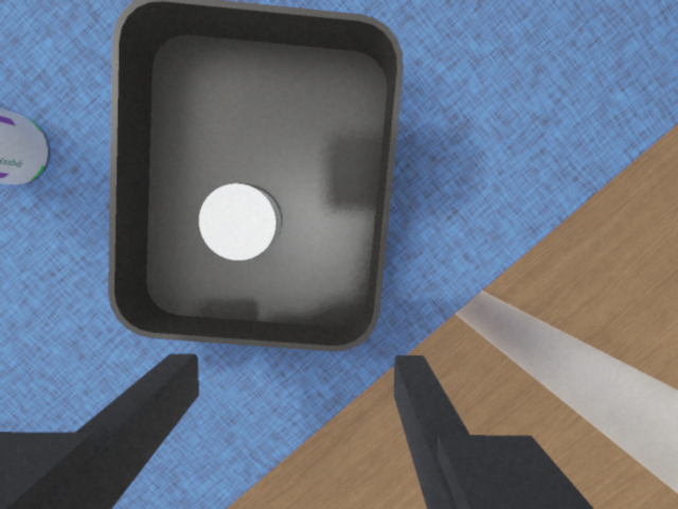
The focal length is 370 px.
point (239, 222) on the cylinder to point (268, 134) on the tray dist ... 0.076 metres
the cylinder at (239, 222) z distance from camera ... 0.26 metres
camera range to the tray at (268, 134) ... 0.285 metres
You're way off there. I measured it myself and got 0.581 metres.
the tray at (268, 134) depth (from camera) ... 0.581 metres
